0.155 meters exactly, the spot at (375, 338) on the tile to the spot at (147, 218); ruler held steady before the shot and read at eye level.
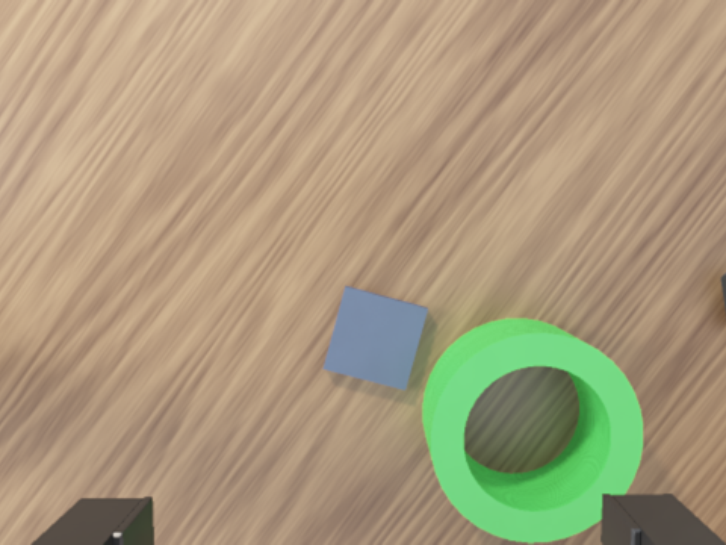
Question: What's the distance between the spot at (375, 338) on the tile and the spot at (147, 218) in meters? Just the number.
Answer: 0.155

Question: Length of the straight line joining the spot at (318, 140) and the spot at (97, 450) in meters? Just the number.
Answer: 0.234

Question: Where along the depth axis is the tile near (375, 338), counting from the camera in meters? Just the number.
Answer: 0.373

